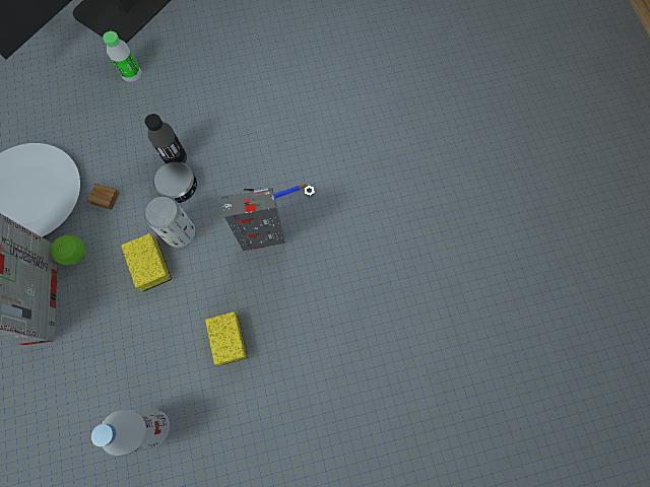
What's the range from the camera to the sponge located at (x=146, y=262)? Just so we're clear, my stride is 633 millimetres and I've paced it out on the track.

Roughly 948 millimetres.

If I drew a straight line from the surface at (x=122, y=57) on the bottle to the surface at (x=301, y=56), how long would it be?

Around 396 millimetres, point to point.

